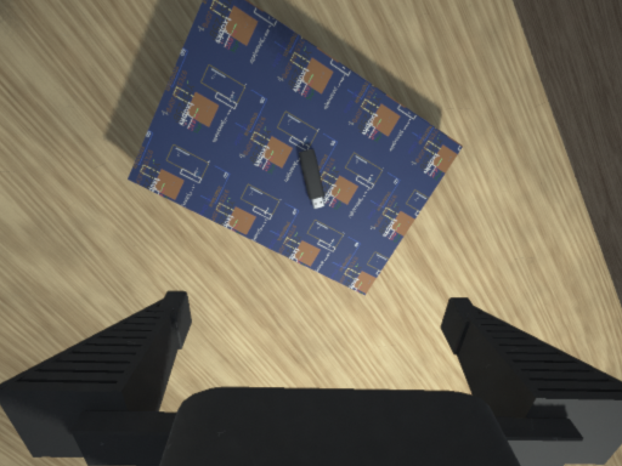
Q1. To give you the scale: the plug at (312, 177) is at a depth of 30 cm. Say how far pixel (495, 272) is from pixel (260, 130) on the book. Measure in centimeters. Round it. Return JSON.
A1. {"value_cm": 31}

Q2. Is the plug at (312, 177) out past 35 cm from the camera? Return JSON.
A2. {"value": false}

